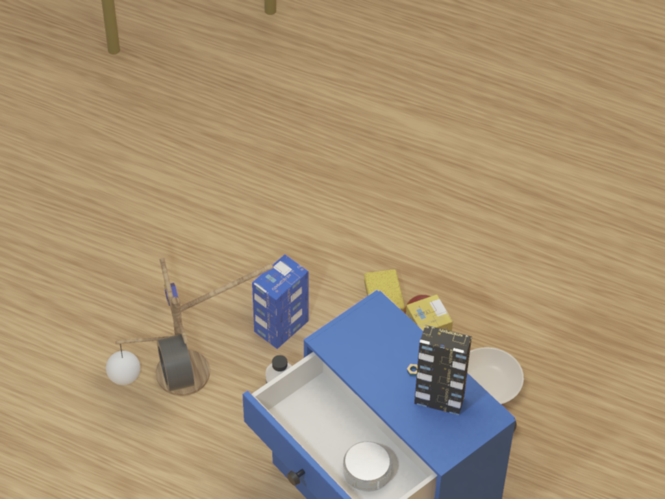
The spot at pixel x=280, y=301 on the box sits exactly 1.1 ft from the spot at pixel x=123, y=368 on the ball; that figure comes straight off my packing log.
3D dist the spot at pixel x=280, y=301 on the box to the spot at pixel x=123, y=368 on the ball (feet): 1.1
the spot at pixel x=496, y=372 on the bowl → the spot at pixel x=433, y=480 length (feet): 1.8
